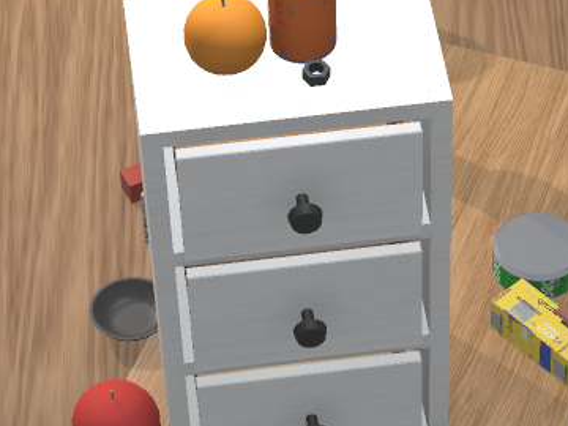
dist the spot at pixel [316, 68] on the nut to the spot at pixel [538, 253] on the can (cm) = 48
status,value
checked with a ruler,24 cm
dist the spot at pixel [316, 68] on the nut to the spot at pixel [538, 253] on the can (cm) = 24
